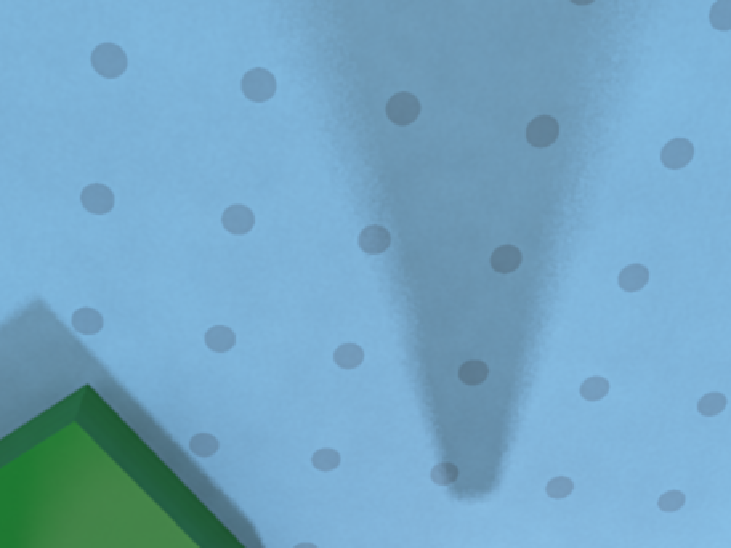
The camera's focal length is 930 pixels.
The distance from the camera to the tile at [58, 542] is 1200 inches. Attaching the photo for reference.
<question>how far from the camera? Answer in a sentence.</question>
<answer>I think there's been a mix-up: it looks like 5 inches, not 1200 inches.</answer>
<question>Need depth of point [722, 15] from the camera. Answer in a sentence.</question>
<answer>The depth is 4.4 inches.</answer>
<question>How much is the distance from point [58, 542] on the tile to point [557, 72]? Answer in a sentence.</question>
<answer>My estimate is 3.6 inches.</answer>
